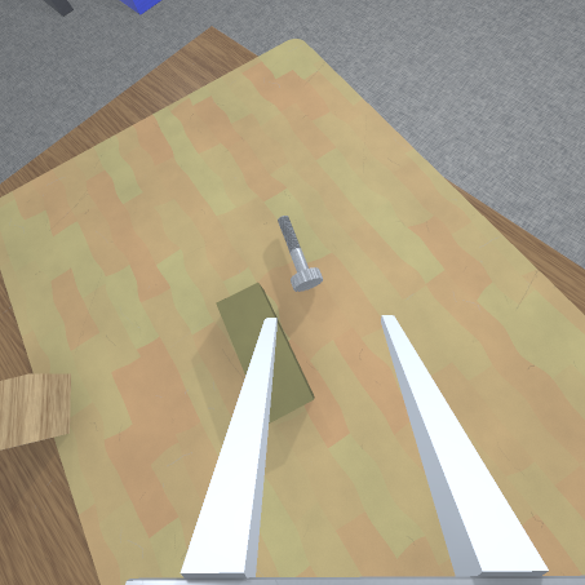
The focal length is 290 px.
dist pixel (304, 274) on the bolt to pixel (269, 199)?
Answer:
0.107 meters
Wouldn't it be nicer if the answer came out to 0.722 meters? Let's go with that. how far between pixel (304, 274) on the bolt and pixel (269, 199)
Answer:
0.107 meters
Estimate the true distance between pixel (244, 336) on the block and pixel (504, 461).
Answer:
0.226 meters
